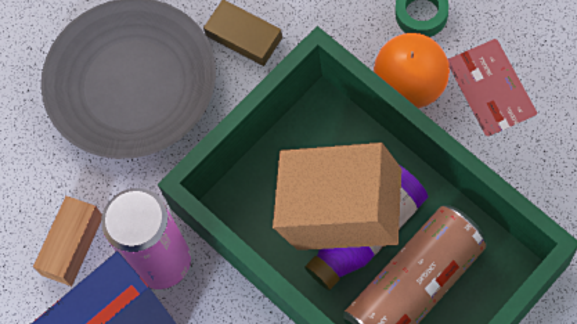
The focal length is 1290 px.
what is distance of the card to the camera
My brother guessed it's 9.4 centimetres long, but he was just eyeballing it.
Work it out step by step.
True size ≈ 8.5 cm
Edges: (471, 48), (512, 125)
Size in the image = √((512 − 471)² + (125 − 48)²) = 87 px
Depth = focal length × true size / size in the image = 1290 × 8.5 / 87 = 126.0 cm
